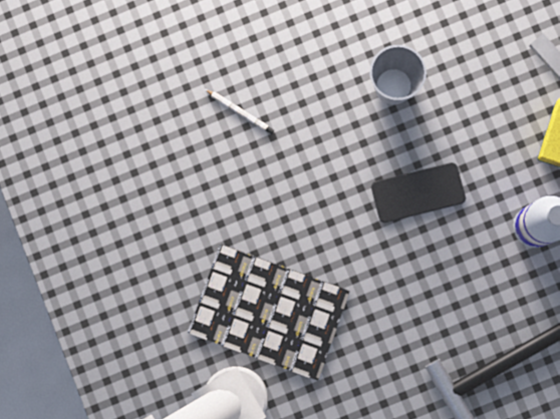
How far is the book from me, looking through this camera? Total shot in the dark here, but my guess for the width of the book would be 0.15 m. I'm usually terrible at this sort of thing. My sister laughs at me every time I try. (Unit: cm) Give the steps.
Actual span: about 15.1 cm
Edges: (253, 356), (284, 268)
Apparent span = sqrt((284 - 253)^2 + (356 - 268)^2) = 93 px
Focal length: about 1170 px
Depth = focal length * actual span / apparent span = 1170 * 15.1 / 93 = 190.0 cm
